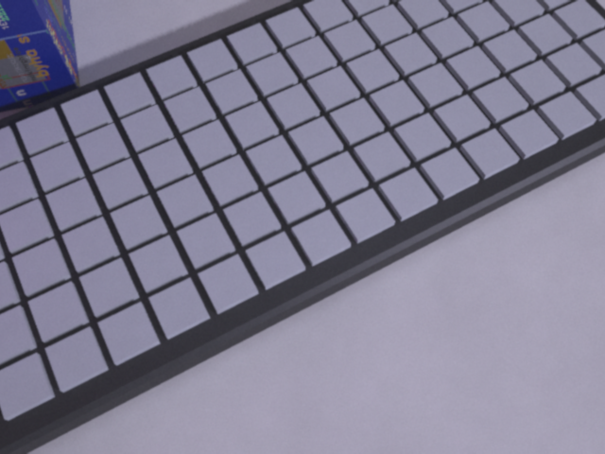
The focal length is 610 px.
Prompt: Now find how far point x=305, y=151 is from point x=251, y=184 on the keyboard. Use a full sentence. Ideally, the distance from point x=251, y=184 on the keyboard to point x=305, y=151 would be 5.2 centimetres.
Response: In the real scene, point x=251, y=184 on the keyboard and point x=305, y=151 are separated by 2.5 centimetres, point to point.

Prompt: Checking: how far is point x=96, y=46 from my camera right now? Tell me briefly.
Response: The distance between the lens and point x=96, y=46 is 28.6 centimetres.

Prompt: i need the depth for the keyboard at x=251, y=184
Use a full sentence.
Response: Seen from the camera, the keyboard at x=251, y=184 lies at a depth of 23.5 centimetres.

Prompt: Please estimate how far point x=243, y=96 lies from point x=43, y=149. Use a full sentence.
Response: A string stretched from point x=243, y=96 to point x=43, y=149 would measure 8.3 centimetres.

